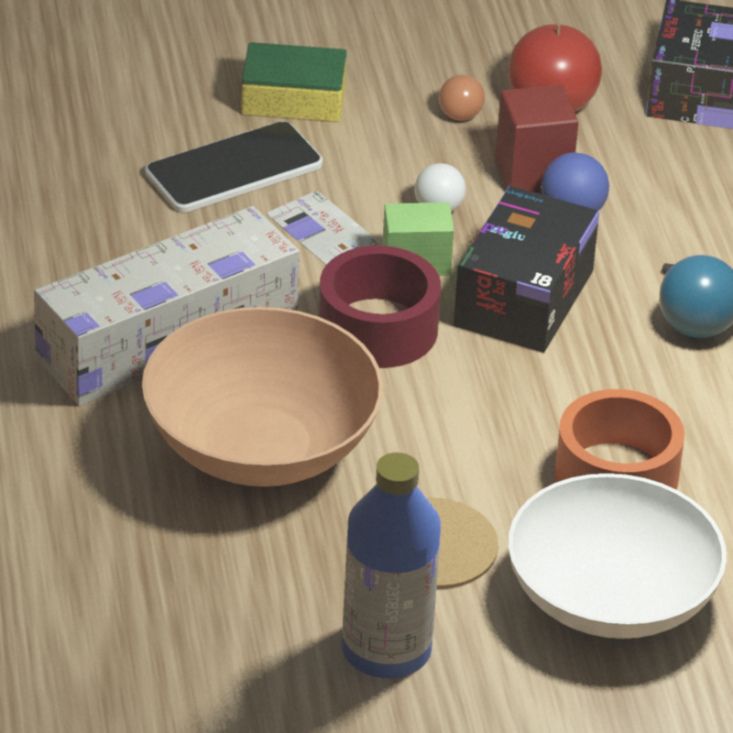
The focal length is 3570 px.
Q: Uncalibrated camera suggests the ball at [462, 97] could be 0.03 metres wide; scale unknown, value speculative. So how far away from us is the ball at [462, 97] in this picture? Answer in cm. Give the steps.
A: True size: about 3.9 cm
Endpoints: (439, 97), (484, 97)
Apparent size = 484 - 439 = 45 px
Depth = focal length * true size / apparent size = 3570 * 3.9 / 45 = 309.4 cm
